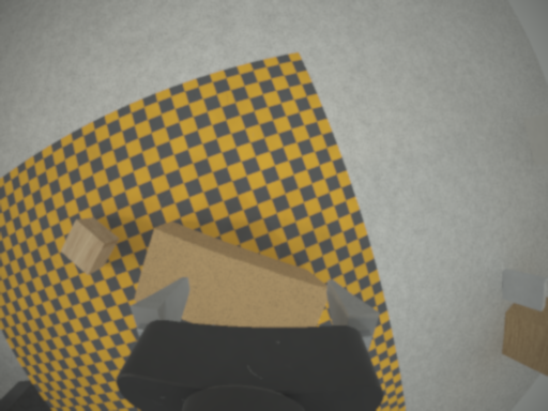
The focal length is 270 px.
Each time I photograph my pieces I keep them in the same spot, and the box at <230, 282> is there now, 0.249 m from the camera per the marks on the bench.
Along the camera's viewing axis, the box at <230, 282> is 0.249 m out.
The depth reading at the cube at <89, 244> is 0.257 m.
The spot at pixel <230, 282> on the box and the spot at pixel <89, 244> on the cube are 0.177 m apart.
